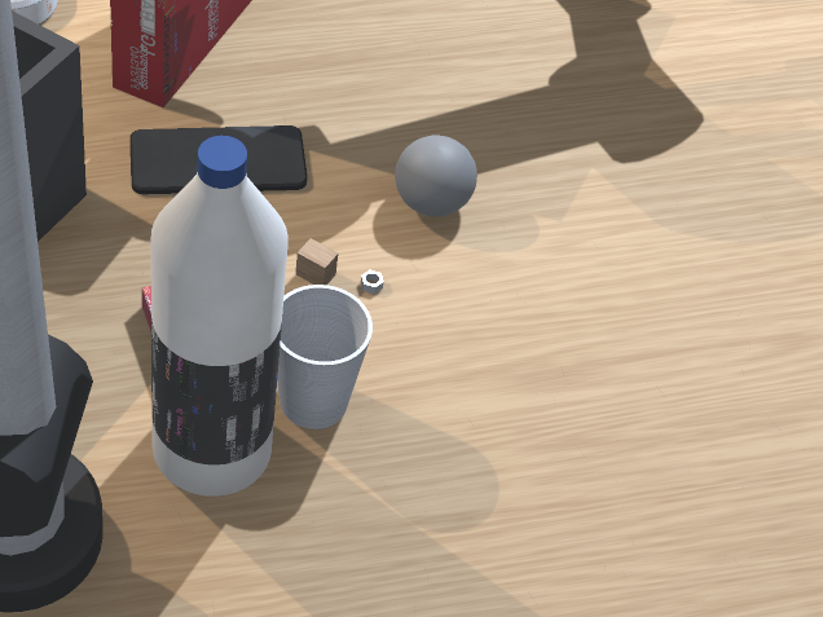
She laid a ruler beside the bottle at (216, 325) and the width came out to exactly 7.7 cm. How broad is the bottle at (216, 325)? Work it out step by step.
True span = 7.7 cm (from the question)
No estimate is needed, so the answer is 7.7 cm.
